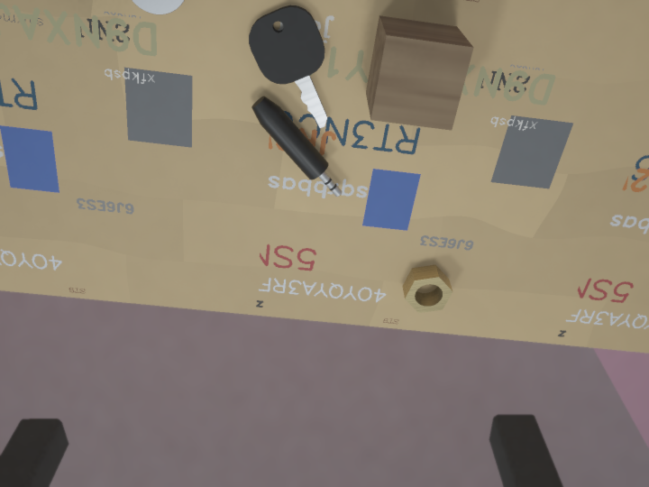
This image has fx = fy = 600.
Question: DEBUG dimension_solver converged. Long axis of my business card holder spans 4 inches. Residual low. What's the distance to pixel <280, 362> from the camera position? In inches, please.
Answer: about 30.7 inches

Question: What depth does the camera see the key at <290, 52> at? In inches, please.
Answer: about 8.8 inches

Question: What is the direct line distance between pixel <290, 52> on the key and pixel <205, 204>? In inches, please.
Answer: about 3 inches

